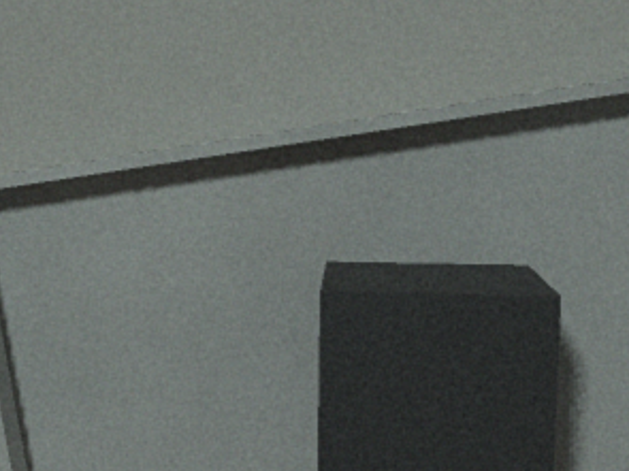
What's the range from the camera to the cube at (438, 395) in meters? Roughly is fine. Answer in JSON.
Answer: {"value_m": 0.2}
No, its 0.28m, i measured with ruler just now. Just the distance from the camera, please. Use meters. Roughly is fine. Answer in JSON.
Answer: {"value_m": 0.28}
